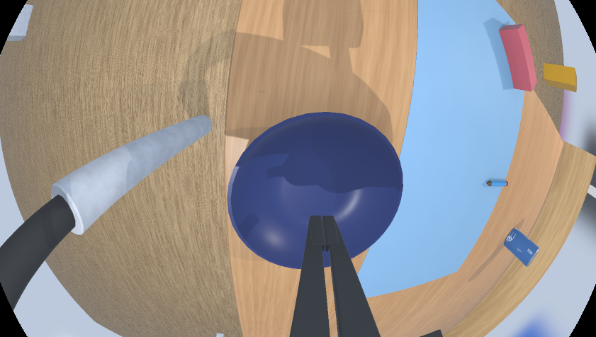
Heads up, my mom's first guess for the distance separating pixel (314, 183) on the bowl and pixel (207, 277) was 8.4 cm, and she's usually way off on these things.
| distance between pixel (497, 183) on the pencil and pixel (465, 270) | 26.9 cm |
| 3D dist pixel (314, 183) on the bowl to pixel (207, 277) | 137.4 cm |
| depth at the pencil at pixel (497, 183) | 21.5 cm |
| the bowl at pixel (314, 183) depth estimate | 18 cm |
